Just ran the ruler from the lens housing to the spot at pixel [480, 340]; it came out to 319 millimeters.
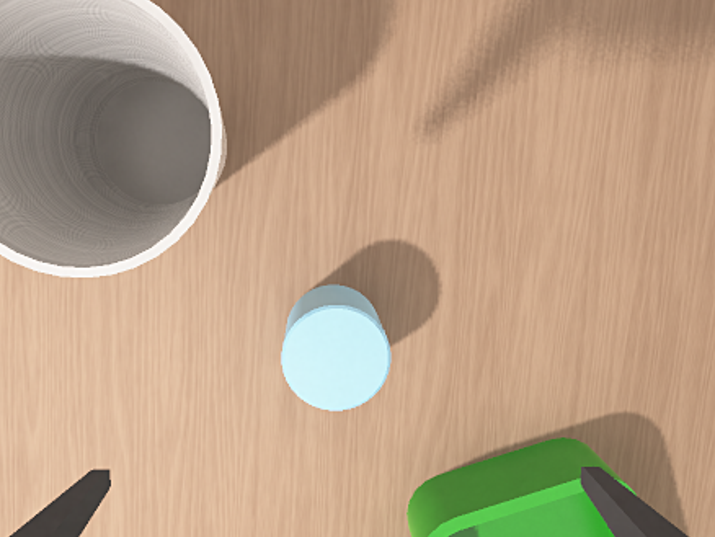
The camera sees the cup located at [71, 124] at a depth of 265 millimeters.
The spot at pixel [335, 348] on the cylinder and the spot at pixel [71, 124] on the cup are 139 millimeters apart.
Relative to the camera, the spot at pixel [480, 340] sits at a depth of 319 millimeters.
